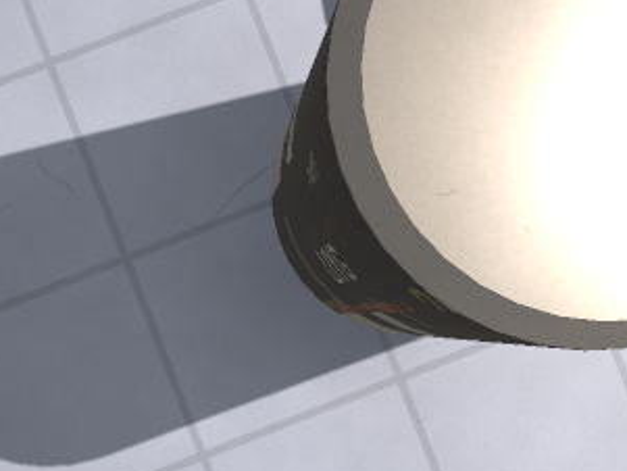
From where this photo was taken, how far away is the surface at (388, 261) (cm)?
11.7 cm
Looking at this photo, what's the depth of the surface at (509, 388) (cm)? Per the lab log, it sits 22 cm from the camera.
22 cm
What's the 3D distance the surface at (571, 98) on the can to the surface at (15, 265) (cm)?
14.9 cm
